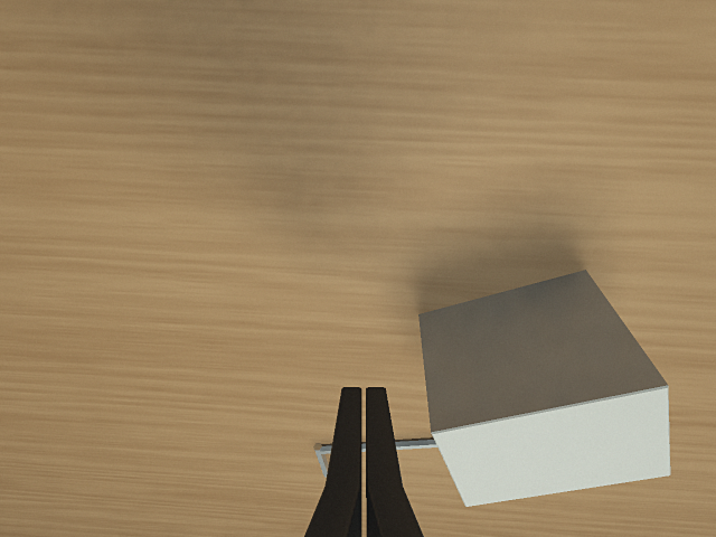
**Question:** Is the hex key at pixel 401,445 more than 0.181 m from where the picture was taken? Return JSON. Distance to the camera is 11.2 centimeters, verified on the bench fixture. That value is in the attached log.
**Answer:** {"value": false}

